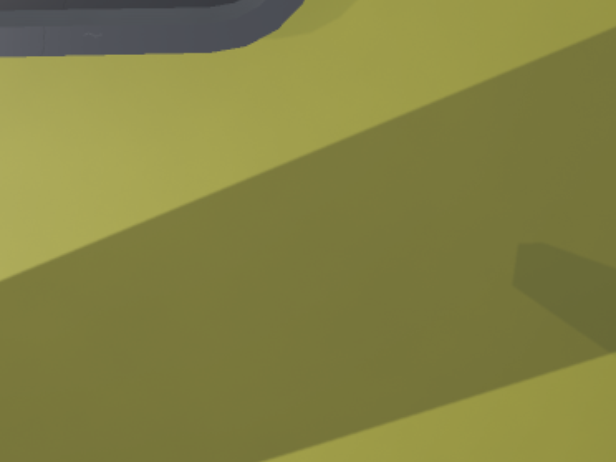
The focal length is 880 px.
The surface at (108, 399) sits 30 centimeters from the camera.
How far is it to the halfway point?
That comes to 15 centimeters.
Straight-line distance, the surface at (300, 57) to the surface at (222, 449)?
It comes to 14 centimeters.
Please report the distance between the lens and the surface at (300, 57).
26 centimeters from the camera.
